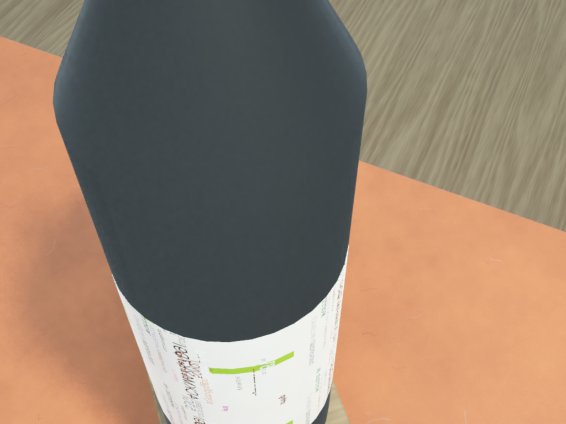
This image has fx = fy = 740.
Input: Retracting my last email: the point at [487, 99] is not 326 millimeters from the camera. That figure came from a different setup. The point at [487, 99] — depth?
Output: 1894 millimeters
